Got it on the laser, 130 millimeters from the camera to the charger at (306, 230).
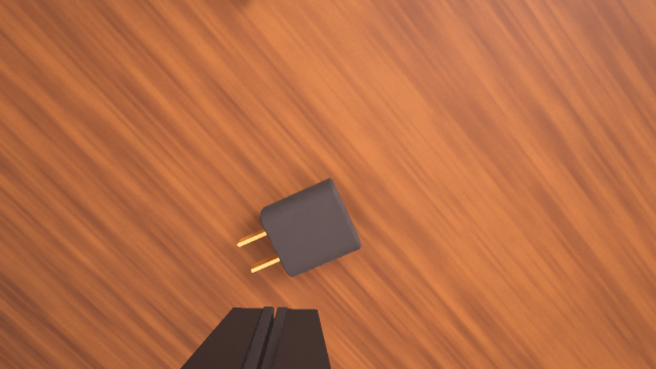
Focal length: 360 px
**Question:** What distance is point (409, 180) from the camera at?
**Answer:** 143 millimeters.

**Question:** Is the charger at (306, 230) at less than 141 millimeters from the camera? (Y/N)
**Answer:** Y.

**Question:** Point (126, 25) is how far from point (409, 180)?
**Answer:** 121 millimeters.

